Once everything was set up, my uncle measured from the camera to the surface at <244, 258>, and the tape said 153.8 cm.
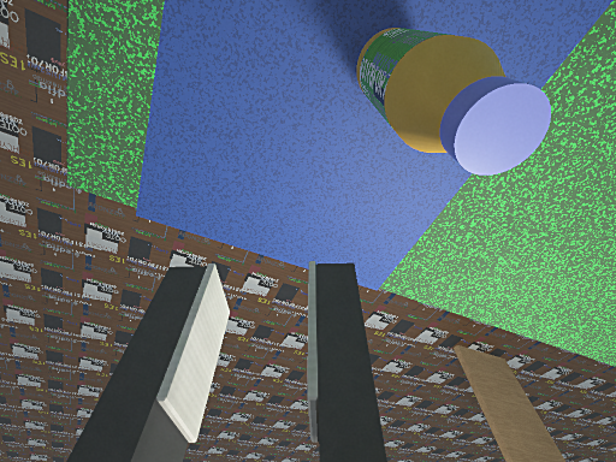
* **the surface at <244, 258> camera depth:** 153.8 cm.
